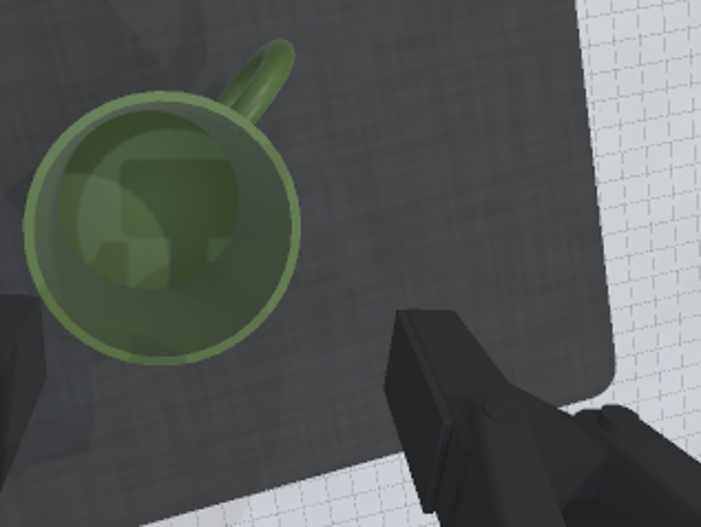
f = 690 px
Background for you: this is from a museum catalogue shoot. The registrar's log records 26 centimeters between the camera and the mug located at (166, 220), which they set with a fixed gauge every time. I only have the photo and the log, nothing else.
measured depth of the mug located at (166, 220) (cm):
26
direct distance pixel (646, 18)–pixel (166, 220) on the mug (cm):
21.8
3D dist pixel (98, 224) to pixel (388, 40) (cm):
13.6
